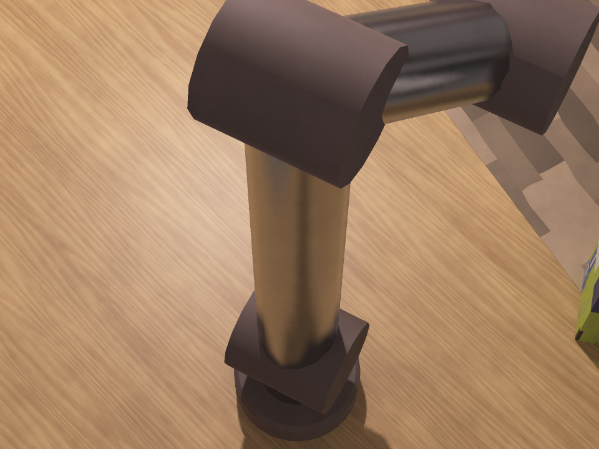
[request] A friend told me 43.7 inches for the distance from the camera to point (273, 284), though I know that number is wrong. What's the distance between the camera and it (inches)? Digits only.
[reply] 34.3
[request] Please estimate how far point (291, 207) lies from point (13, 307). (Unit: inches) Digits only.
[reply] 19.1
